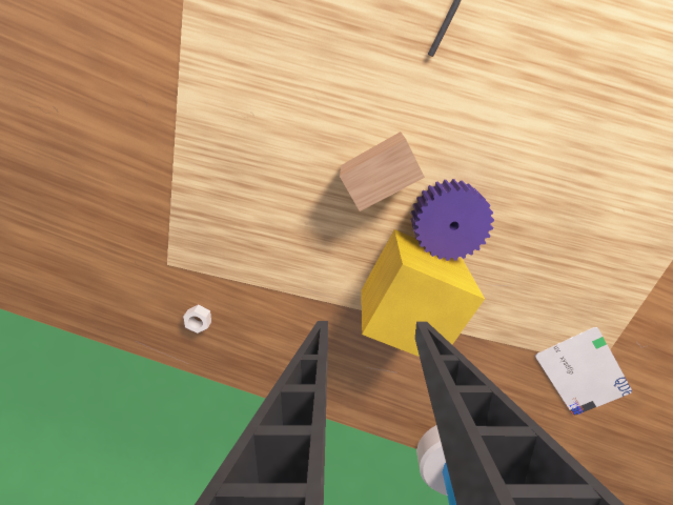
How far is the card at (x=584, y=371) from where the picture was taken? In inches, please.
about 13.4 in
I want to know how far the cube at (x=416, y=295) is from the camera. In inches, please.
about 9.8 in
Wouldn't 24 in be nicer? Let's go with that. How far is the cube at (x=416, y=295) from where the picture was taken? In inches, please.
about 9.8 in
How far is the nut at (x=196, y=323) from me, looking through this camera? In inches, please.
about 13.1 in
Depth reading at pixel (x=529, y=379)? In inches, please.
about 13.7 in
